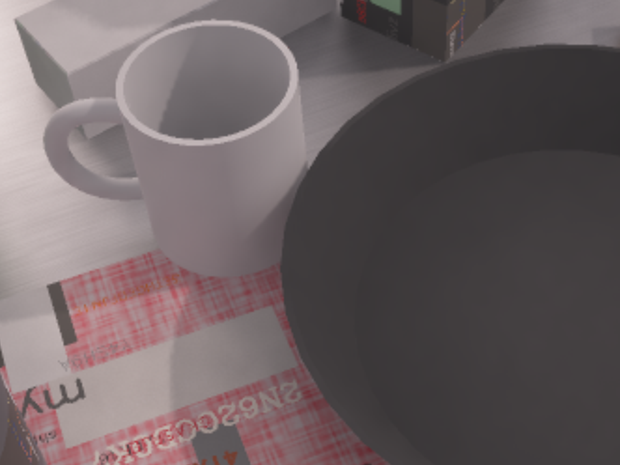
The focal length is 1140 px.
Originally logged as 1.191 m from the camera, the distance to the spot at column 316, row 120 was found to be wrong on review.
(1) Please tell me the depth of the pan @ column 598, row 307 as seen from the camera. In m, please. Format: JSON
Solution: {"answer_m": 0.468}
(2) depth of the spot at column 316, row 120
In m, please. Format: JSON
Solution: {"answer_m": 0.556}
